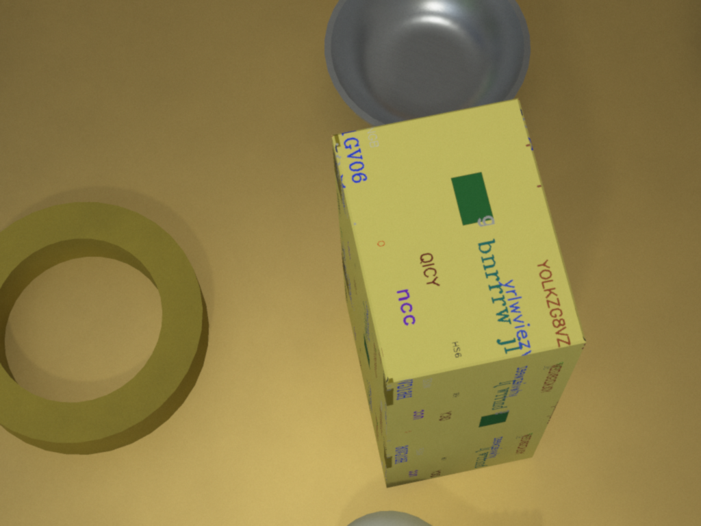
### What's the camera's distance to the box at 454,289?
456 millimeters

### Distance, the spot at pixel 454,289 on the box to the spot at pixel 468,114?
63 millimeters

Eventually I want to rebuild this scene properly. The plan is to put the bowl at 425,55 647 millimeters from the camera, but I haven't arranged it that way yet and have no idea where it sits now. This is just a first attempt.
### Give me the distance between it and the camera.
681 millimeters

